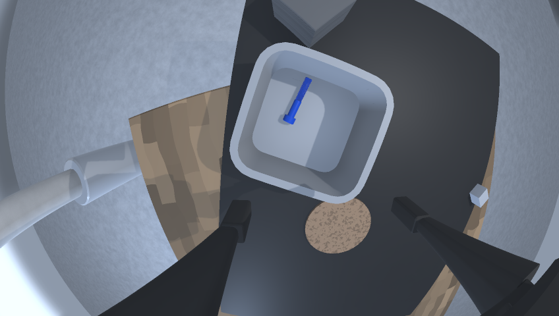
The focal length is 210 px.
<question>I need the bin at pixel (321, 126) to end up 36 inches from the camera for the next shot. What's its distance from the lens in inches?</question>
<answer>approximately 8.7 inches</answer>
